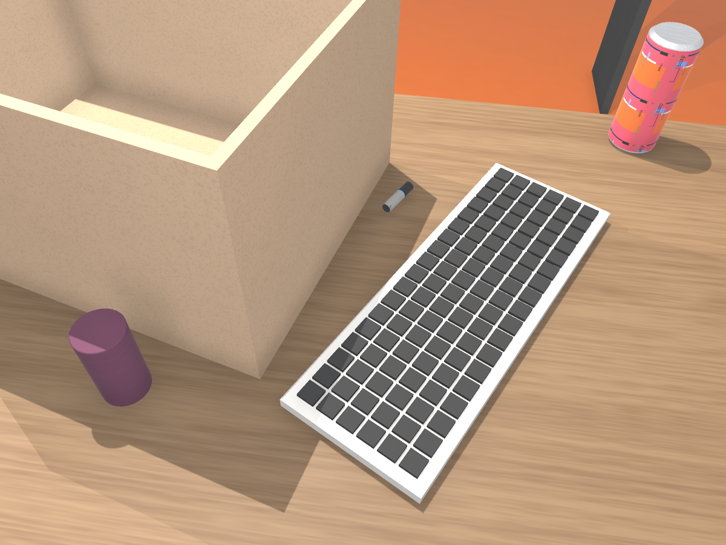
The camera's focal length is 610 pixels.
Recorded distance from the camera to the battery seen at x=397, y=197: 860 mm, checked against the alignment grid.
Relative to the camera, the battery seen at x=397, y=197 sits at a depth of 860 mm.
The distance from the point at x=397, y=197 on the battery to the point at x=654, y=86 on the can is 396 mm.
